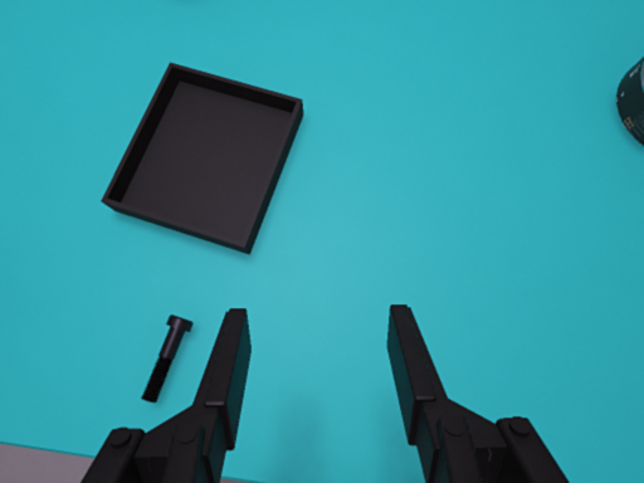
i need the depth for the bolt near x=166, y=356 0.257 m
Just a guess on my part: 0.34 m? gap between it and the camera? 0.257 m
